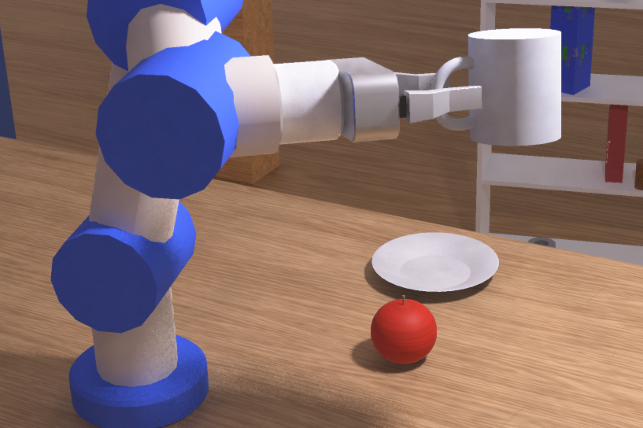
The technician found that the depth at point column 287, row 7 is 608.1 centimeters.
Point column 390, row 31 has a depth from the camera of 569.3 centimeters.
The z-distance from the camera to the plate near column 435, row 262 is 190.3 centimeters.
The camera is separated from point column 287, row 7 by 608.1 centimeters.
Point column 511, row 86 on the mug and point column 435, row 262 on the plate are 62.9 centimeters apart.
